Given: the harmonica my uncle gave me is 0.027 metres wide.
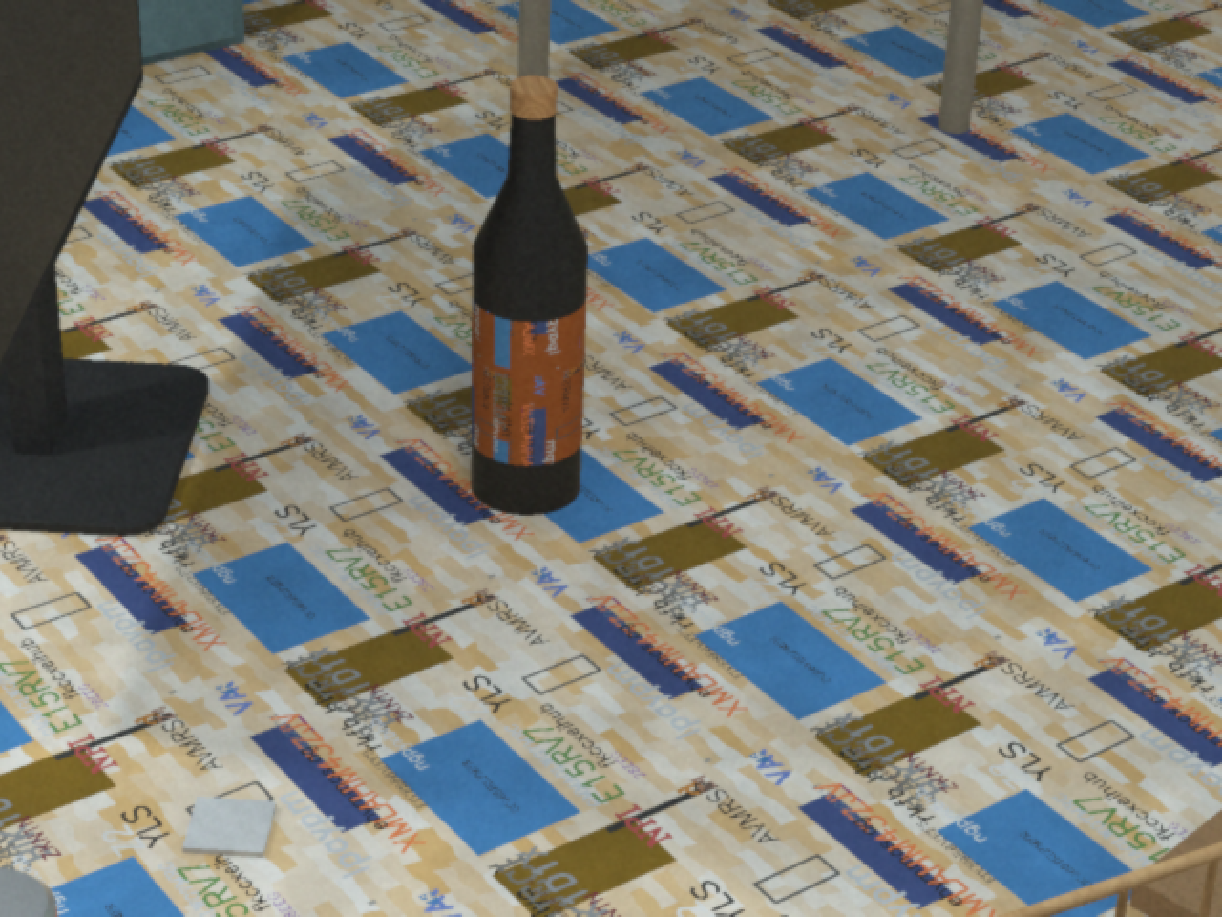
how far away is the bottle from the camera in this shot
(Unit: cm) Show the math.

Real span: about 7.4 cm
Edge pixels: (472, 296), (585, 296)
Span in the image = 585 - 472 = 113 px
Focal length: about 2760 px
Depth = focal length * real span / span in the image = 2760 * 7.4 / 113 = 180.7 cm
